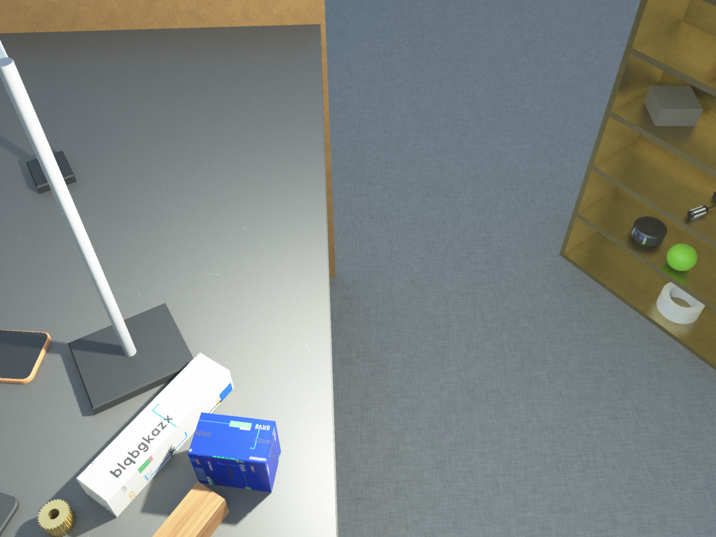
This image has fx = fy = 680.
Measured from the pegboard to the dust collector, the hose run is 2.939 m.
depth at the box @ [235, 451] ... 0.683 m
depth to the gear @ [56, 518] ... 0.685 m
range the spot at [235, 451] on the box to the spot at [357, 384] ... 1.063 m
